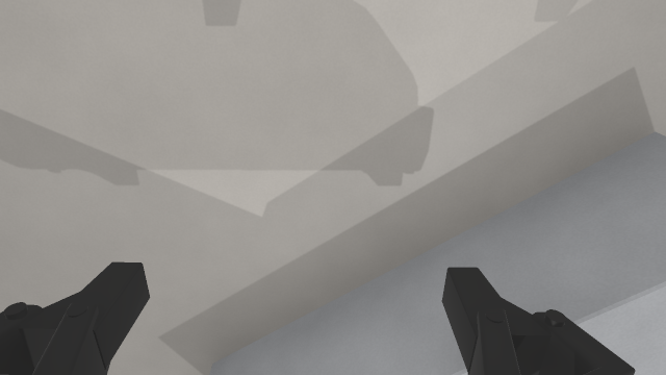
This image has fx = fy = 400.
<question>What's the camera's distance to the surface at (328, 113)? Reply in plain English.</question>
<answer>Measured from the camera, the surface at (328, 113) is 150 mm away.</answer>
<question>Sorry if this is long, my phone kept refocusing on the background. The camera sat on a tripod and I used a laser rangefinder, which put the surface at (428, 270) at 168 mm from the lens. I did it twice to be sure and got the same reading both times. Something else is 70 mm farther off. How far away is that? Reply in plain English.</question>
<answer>That would be 238 mm.</answer>
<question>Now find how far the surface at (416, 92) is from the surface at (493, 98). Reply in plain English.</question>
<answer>The distance from the surface at (493, 98) to the surface at (416, 92) is 29 mm.</answer>
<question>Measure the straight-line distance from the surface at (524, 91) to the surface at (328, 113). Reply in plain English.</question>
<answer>The segment joining the surface at (524, 91) and the surface at (328, 113) has a length of 72 mm.</answer>
